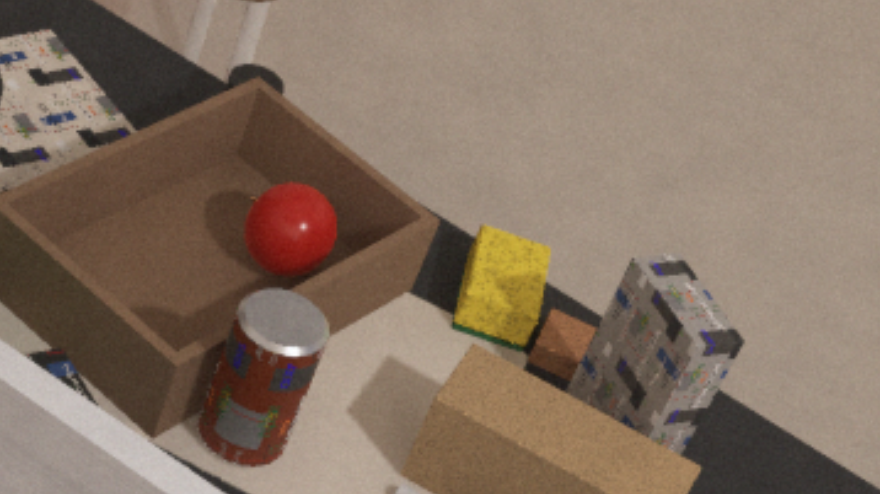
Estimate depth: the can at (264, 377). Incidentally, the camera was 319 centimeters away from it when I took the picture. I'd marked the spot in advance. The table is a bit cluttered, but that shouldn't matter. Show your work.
Distance from the camera: about 319.0 cm (as stated)
So the depth is 319.0 cm.
